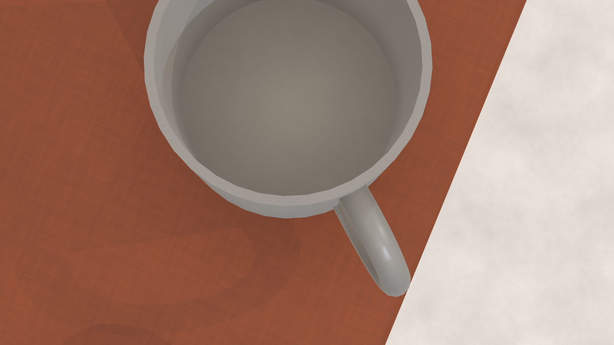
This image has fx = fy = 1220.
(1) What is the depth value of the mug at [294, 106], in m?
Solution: 0.456 meters.
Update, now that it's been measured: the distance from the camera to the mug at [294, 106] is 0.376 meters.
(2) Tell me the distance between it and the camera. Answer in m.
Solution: 0.376 meters.
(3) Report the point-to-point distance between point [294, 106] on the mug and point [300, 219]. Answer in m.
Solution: 0.035 meters.
